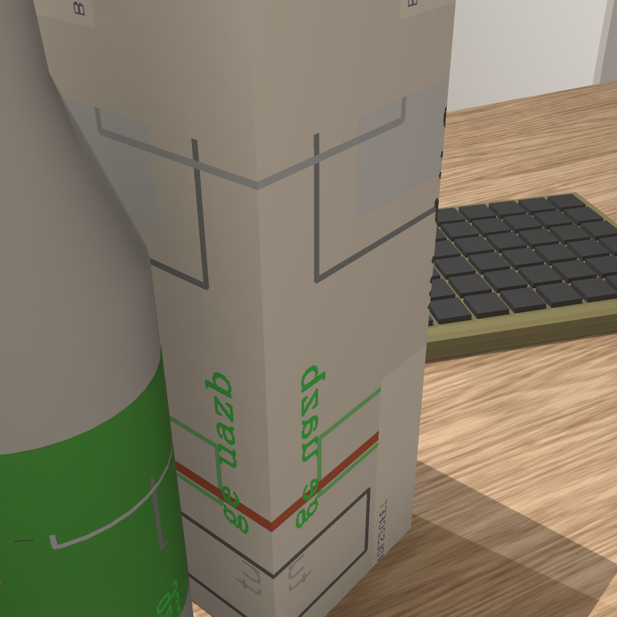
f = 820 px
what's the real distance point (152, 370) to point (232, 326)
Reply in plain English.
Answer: The straight-line distance between point (152, 370) and point (232, 326) is 2.3 centimeters.
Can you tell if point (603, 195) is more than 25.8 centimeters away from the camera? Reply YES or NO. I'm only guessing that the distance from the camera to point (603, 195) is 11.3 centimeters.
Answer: YES
